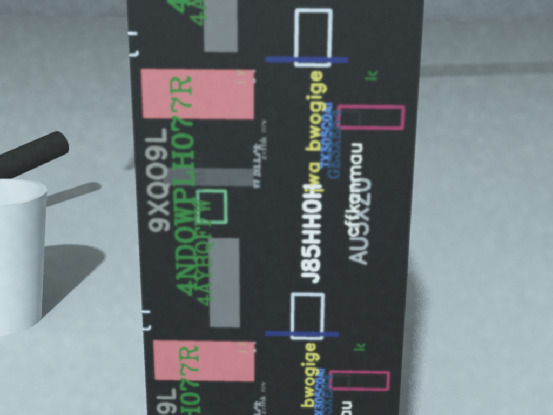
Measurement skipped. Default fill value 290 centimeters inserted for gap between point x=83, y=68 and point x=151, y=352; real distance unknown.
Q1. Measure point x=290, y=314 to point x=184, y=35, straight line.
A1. 6 centimeters

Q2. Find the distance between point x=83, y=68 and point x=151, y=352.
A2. 166.7 centimeters

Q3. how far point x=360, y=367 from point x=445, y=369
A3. 27 centimeters

